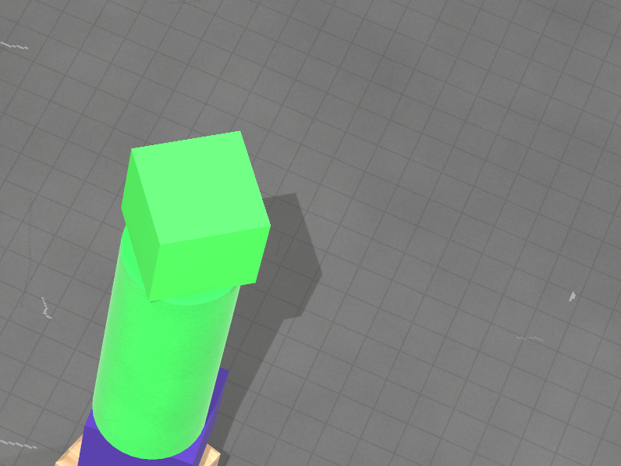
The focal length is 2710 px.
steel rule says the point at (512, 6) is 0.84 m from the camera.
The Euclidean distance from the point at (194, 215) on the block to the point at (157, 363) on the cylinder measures 0.055 m.
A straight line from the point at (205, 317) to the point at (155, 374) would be 0.028 m long.
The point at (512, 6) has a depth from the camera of 0.84 m.
